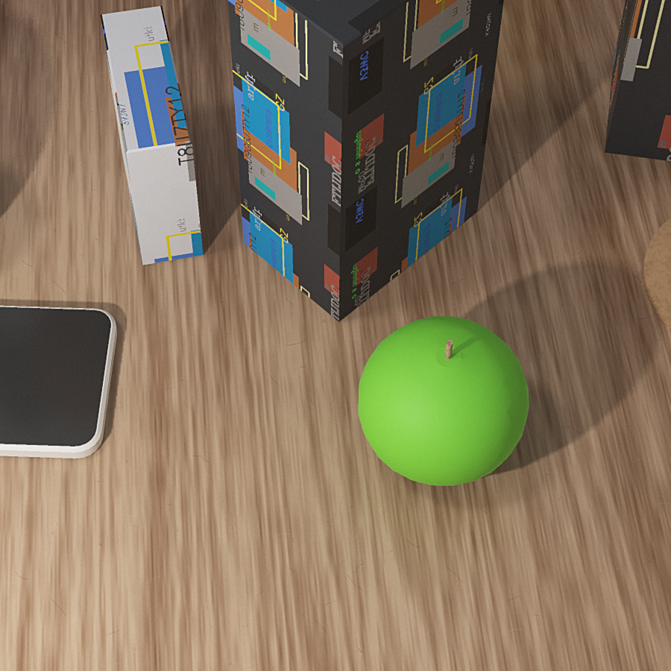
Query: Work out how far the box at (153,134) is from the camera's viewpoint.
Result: 27 in
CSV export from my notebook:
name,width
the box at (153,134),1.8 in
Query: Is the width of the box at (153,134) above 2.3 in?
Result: no
